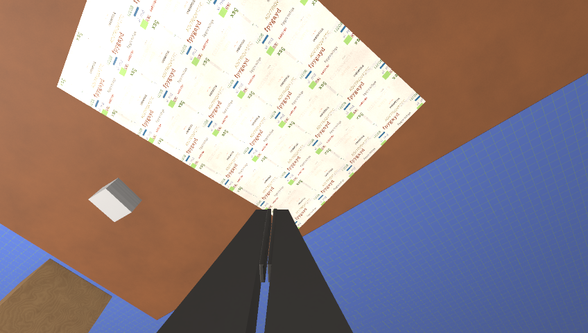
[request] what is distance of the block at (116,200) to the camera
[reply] ~293 mm
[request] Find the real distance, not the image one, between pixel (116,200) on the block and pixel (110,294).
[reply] ~1656 mm
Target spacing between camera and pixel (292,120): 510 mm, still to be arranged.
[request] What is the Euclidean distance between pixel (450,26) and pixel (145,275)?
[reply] ~474 mm
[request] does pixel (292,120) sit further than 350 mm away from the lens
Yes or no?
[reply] no
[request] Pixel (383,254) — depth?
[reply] ~1387 mm
